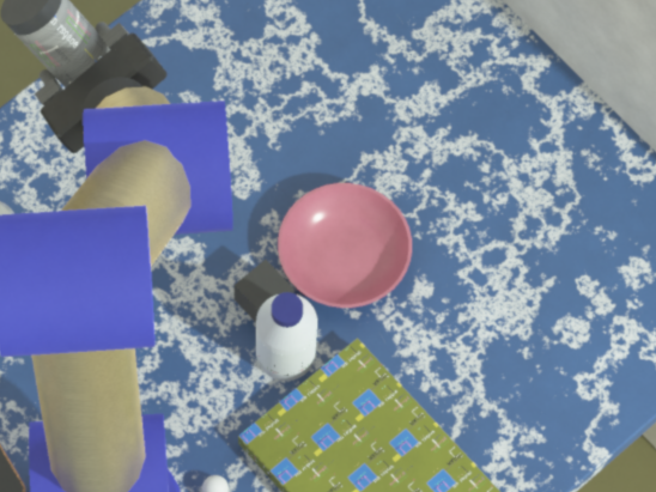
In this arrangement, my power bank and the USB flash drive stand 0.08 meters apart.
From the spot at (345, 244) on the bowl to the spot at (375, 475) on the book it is 0.24 meters.
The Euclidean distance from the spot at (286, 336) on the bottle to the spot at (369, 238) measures 0.19 meters.
